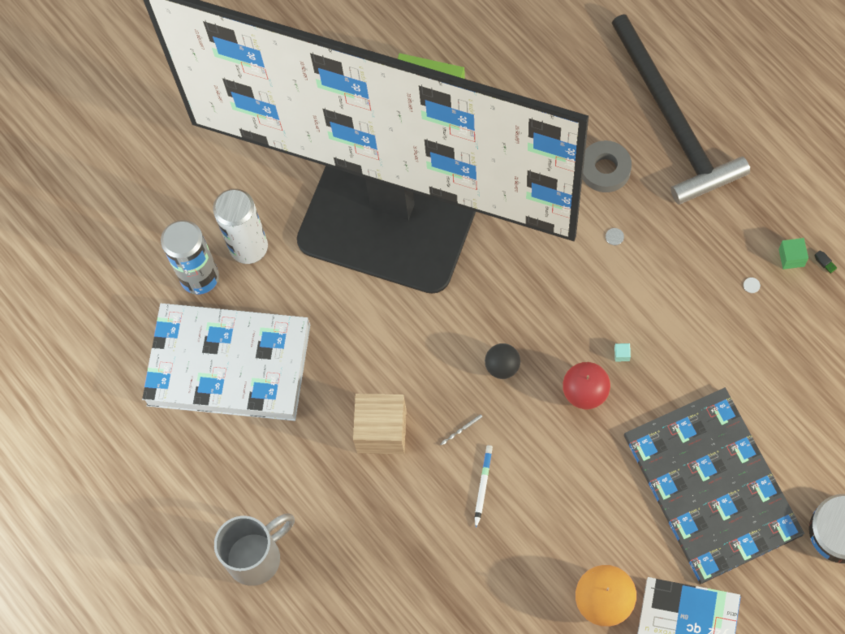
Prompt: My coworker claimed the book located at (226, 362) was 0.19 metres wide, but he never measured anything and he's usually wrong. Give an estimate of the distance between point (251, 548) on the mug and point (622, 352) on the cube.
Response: 0.55 metres

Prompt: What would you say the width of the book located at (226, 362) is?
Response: 0.14 metres

